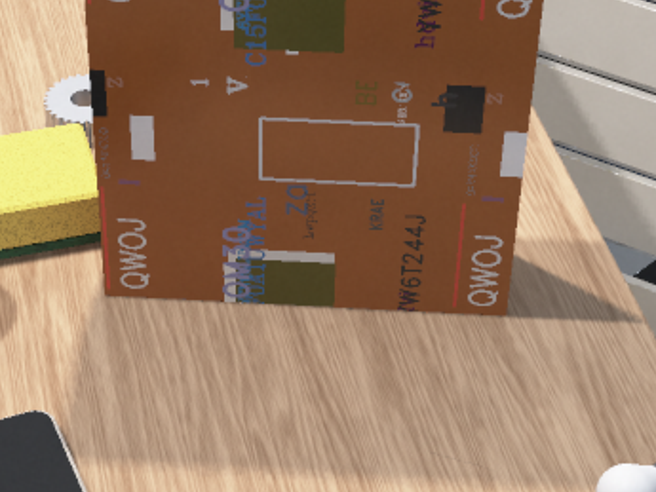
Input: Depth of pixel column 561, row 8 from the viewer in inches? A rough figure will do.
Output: 84
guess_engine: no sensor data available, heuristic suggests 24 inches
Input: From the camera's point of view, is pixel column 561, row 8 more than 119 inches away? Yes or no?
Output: No.
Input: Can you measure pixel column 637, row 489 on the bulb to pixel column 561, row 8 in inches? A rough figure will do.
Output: 52
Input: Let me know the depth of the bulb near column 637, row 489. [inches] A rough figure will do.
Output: 34
